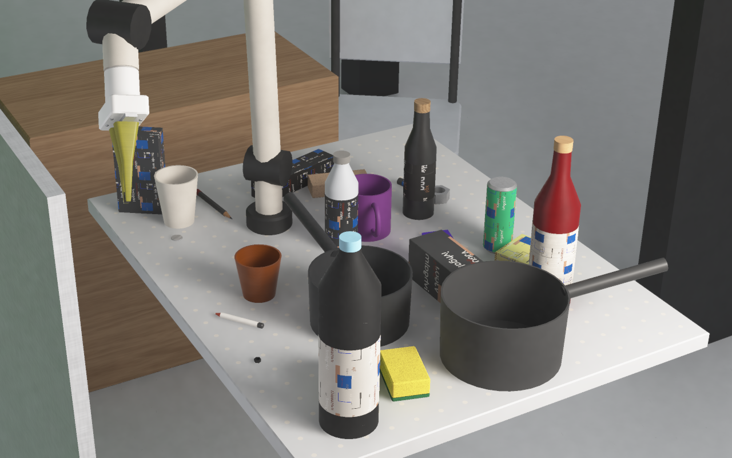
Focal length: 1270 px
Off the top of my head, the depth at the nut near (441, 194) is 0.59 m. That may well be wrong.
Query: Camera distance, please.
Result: around 2.45 m
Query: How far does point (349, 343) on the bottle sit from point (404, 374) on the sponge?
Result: around 0.19 m
